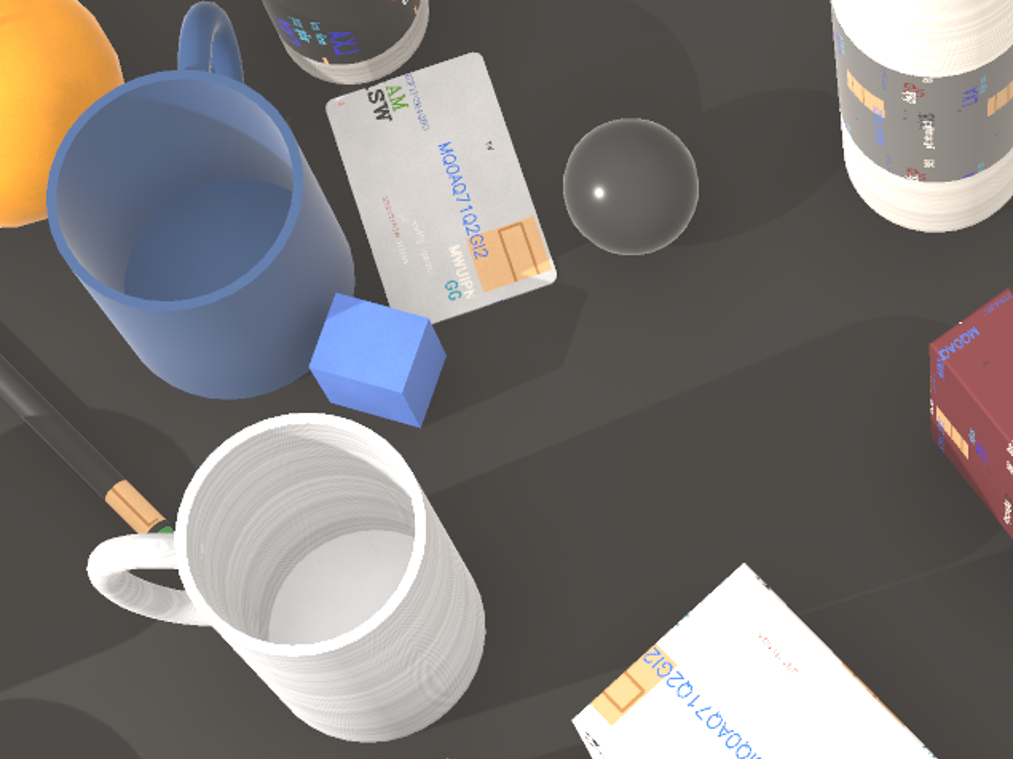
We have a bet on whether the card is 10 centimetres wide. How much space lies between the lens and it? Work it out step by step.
Physical size ≈ 5.3 cm
Endpoints: (362, 218), (518, 166)
Size in pixels = √((518 − 362)² + (218 − 166)²) = 164 px
Focal length ≈ 3000 px
Depth = focal length × physical size / size in pixels = 3000 × 5.3 / 164 = 97.0 cm
